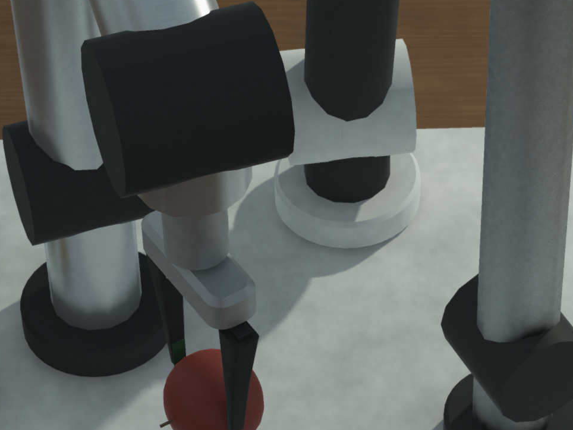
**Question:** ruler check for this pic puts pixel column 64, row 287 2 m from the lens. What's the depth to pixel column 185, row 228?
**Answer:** approx. 1.53 m

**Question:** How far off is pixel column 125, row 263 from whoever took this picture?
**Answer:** approx. 1.99 m

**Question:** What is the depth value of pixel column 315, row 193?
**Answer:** approx. 2.12 m

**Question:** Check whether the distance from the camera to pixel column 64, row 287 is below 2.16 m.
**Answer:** yes

